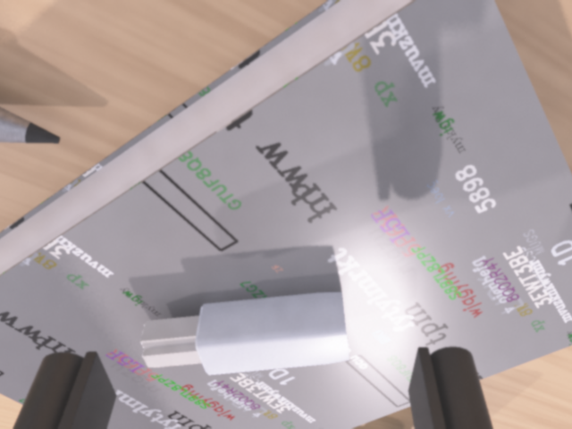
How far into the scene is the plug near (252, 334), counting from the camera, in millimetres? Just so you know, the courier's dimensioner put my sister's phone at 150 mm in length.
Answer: about 131 mm
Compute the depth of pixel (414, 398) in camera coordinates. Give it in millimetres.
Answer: about 112 mm
